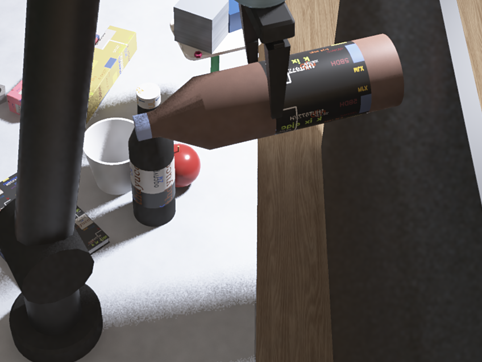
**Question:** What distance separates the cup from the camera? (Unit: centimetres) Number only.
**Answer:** 140.7

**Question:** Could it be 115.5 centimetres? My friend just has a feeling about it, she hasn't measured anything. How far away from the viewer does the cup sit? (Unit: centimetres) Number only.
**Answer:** 140.7

